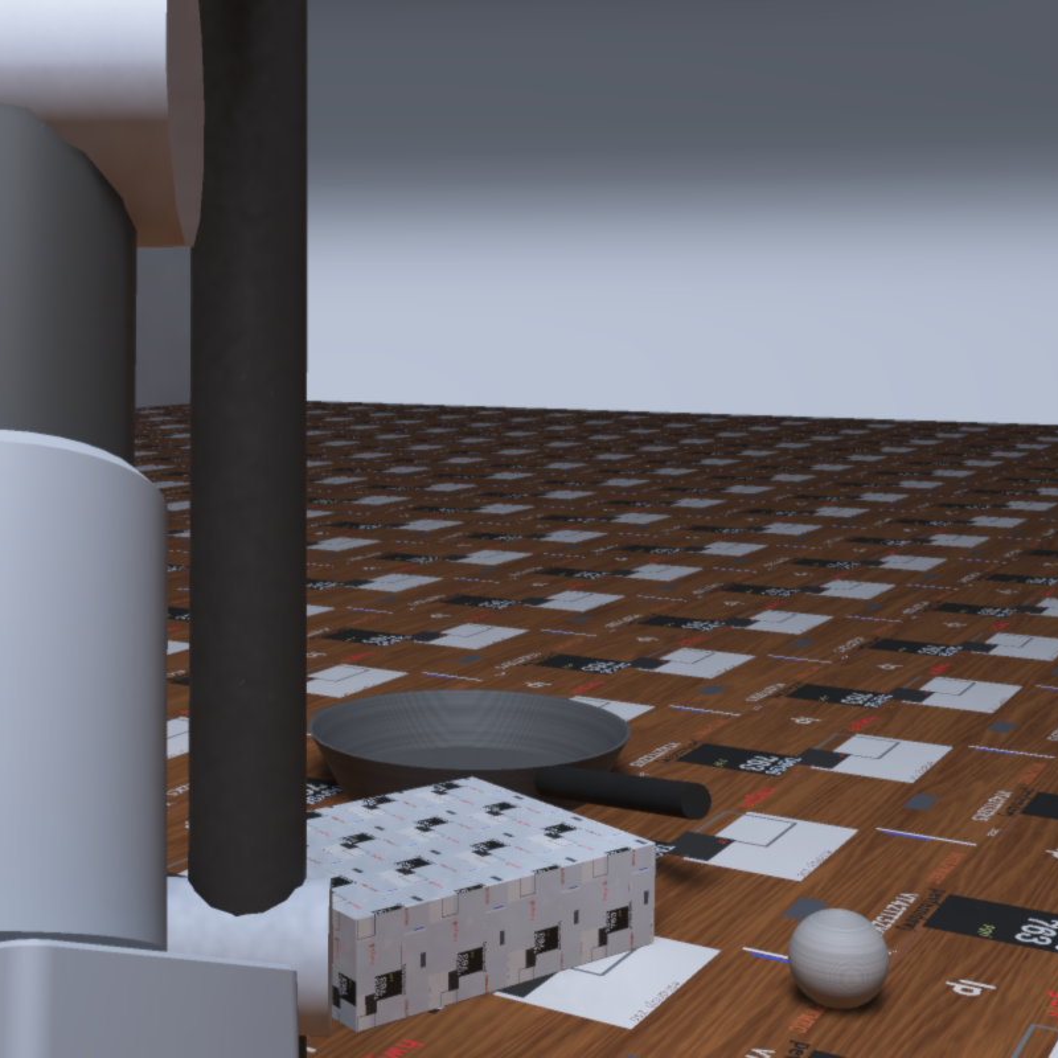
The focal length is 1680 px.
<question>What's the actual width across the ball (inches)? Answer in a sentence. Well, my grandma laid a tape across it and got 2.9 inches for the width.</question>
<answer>That's given as 2.9 inches.</answer>
